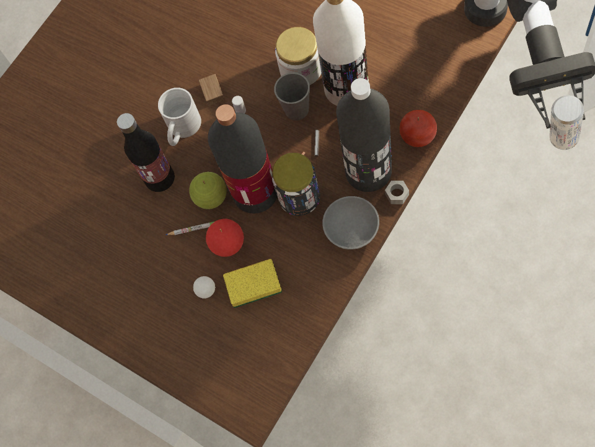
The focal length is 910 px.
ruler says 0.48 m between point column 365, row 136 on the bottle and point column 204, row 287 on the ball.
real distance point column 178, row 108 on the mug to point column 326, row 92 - 0.36 m
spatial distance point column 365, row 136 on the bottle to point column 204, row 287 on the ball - 0.48 m
